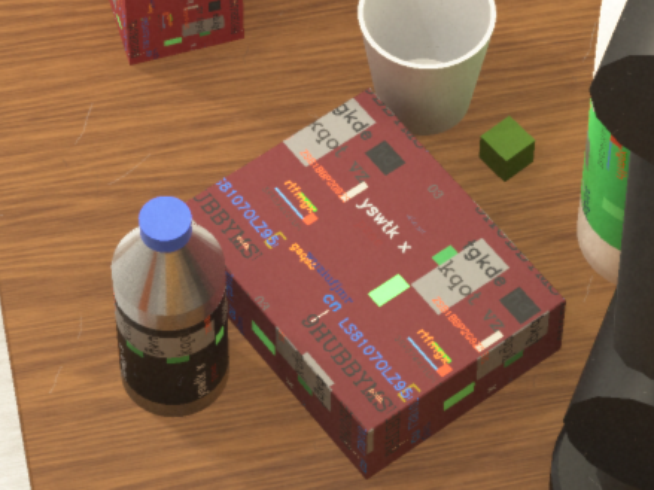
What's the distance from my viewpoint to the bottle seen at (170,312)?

About 2.02 meters.

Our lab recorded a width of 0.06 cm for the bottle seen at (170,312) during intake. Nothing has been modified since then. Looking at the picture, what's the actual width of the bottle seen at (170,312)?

I think there's been a mix-up: it looks like 0.06 meters, not 0.06 cm.

